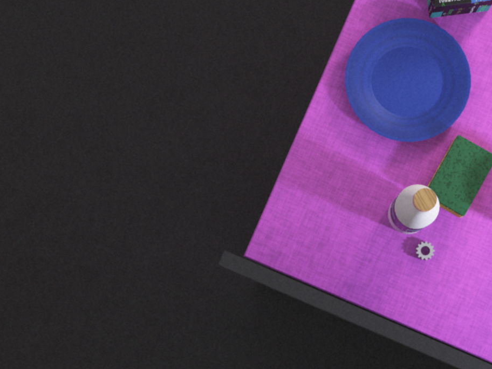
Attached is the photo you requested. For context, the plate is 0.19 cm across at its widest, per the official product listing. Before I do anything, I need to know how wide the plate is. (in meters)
That 0.19 cm doesn't fit this picture. I'd estimate 0.19 m.
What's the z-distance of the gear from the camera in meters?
1.58 m
